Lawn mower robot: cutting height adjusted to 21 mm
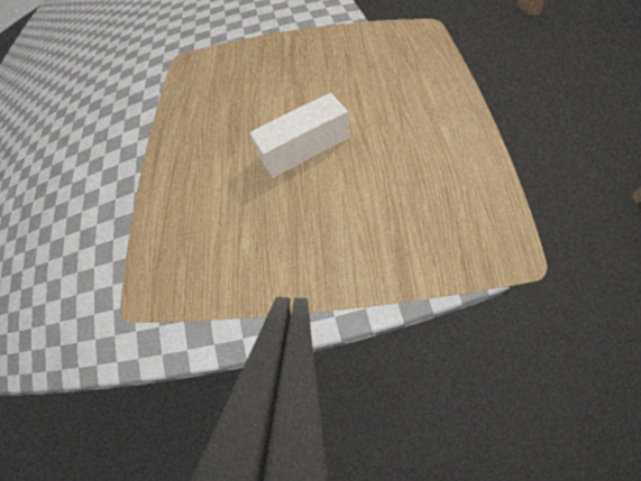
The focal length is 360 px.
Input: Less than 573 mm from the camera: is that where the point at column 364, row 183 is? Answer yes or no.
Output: Yes
